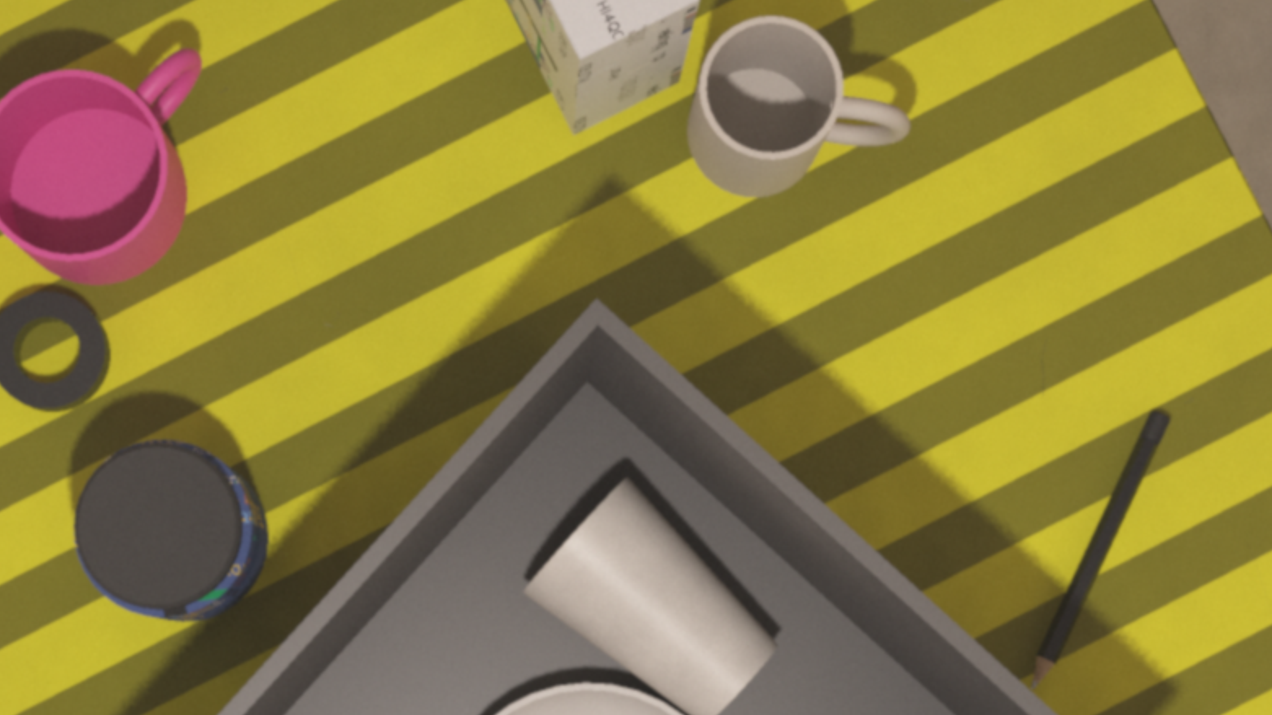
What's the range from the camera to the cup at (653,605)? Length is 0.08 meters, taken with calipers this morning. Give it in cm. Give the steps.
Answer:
Actual size = 8.0 cm (given)
Opposite edges: (573, 533), (743, 685)
Size in the image = sqrt((743 - 573)**2 + (685 - 533)**2) = 228 px
Focal length ~ 2840 px
Depth = focal length * actual size / size in the image = 2840 * 8.0 / 228 = 99.6 cm
